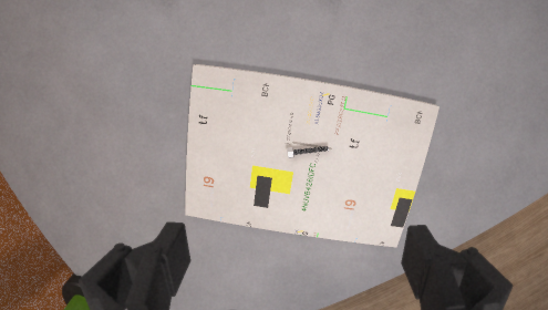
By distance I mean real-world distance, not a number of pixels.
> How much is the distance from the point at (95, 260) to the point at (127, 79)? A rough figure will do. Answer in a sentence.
The distance is about 27 centimetres.
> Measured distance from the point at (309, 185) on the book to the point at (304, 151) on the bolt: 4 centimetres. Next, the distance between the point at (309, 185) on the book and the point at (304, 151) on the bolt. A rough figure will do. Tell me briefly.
4 centimetres, going by the figure you gave.
